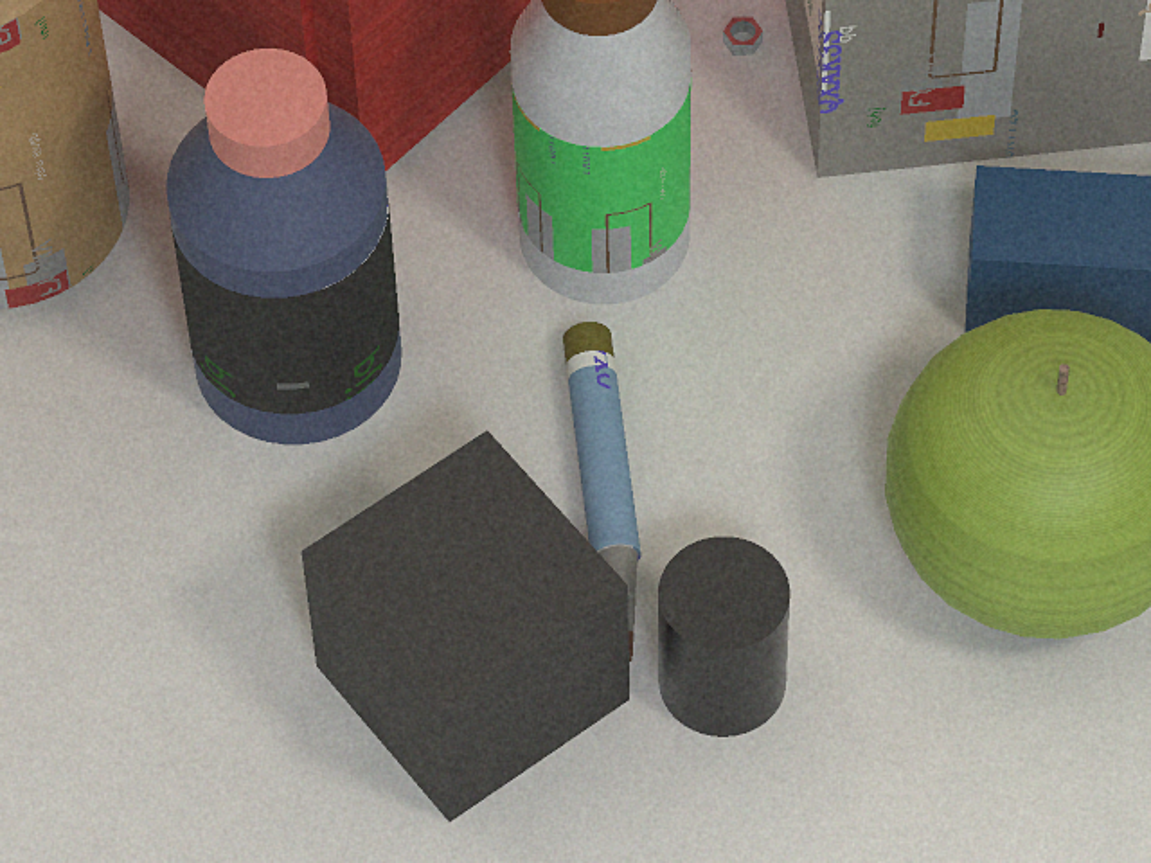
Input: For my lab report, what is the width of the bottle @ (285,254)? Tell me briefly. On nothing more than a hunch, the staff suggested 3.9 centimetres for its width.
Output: 5.4 centimetres
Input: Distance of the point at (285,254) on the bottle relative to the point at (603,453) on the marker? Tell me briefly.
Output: Around 10.6 centimetres, point to point.
